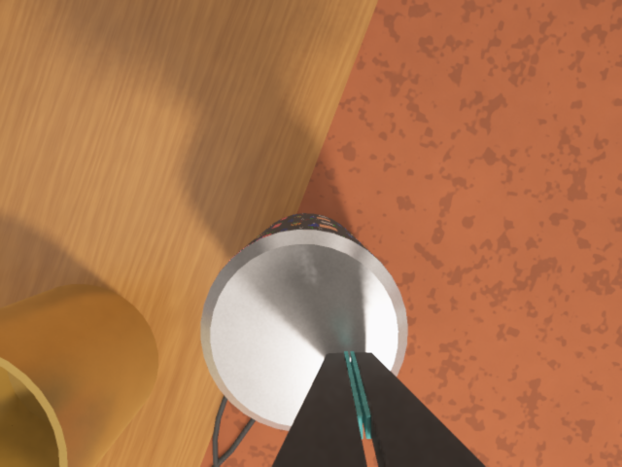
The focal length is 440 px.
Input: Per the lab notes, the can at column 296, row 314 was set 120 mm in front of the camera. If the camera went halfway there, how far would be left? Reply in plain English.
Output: That would be 60 mm.
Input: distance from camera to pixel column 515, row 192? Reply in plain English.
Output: 225 mm from the camera.
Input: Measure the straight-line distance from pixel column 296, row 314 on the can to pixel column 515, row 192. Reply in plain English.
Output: I get 156 mm.
